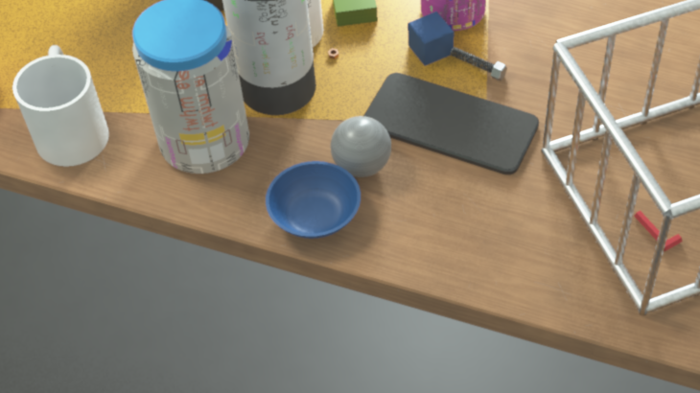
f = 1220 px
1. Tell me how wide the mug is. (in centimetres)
I'd say 6.7 centimetres.
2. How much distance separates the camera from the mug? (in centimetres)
About 110.6 centimetres.
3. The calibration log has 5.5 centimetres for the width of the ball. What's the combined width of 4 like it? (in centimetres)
That would be 22 centimetres.
